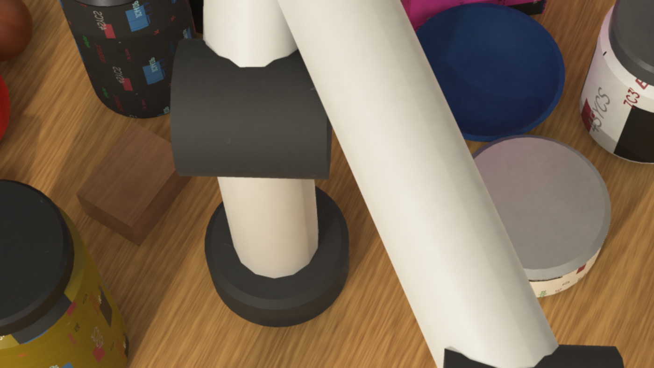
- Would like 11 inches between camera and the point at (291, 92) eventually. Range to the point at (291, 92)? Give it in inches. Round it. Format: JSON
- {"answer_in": 19}
